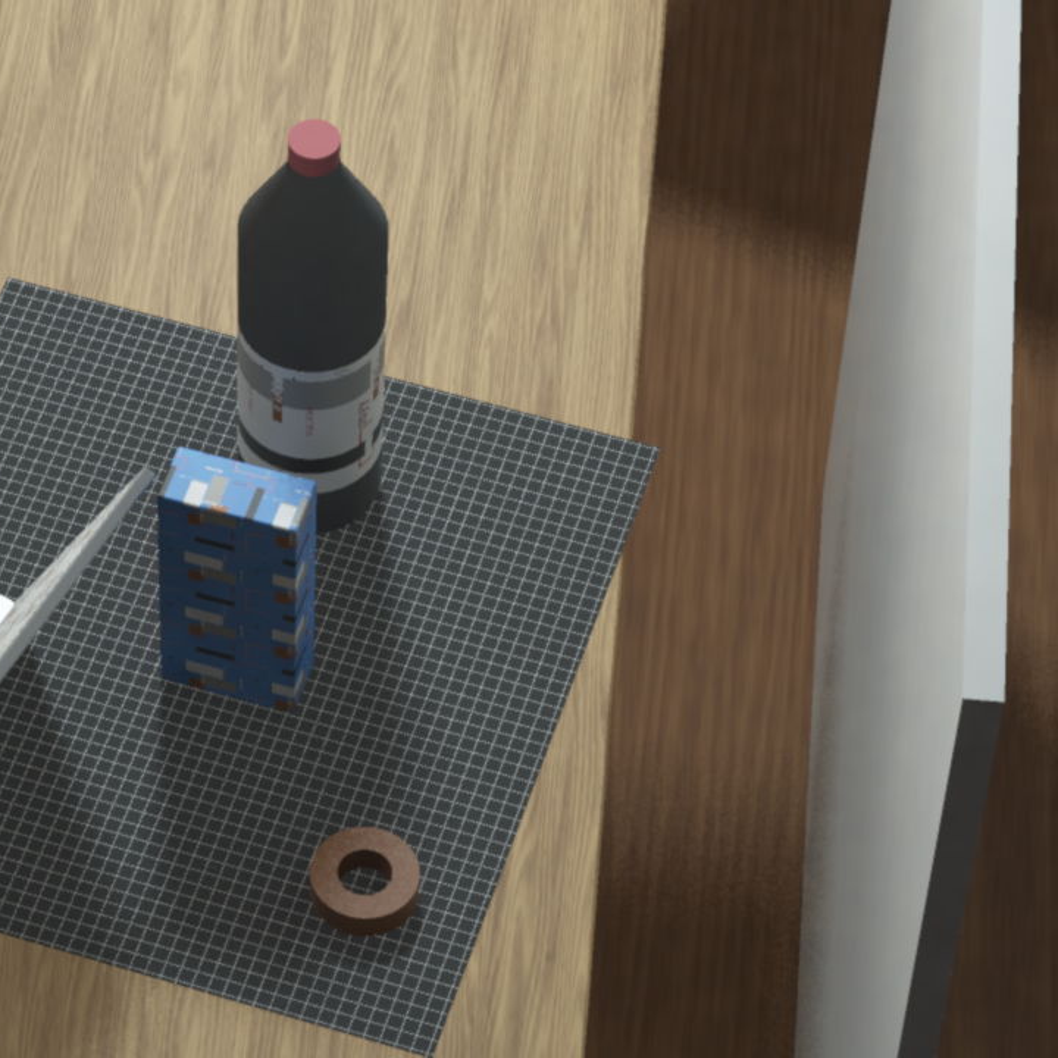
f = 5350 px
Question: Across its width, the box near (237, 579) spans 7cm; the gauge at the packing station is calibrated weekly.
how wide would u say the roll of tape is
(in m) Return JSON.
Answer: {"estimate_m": 0.05}

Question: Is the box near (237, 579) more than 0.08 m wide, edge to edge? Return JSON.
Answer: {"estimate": false}

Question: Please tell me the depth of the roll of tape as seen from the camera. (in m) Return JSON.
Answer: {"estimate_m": 2.36}

